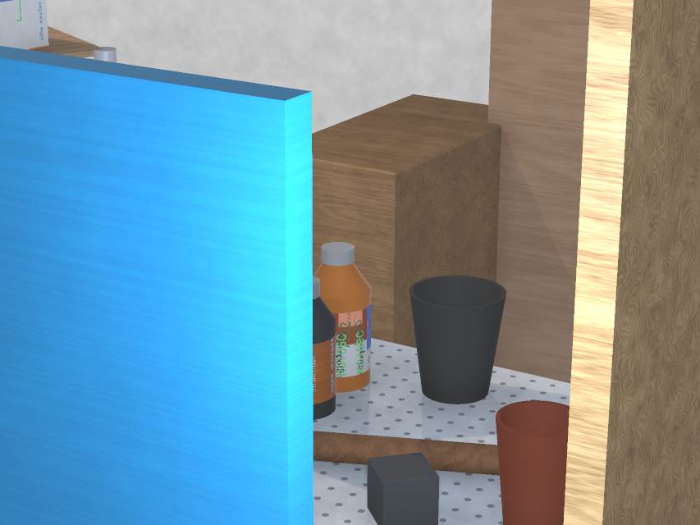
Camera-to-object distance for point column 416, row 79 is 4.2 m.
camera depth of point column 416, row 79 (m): 4.2
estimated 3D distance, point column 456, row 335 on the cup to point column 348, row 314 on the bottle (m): 0.1
